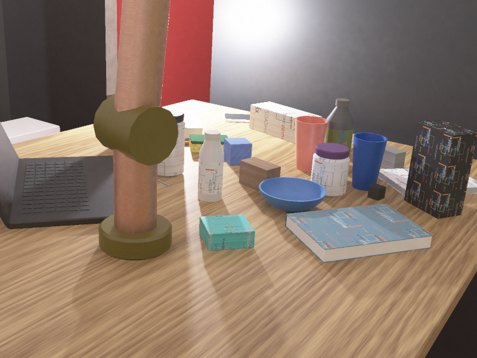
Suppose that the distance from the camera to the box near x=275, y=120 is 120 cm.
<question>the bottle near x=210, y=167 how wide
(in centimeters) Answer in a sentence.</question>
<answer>In reality, the bottle near x=210, y=167 is 3.5 cm wide.</answer>
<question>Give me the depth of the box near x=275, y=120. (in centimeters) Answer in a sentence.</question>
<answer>The camera sees the box near x=275, y=120 at a depth of 120 cm.</answer>
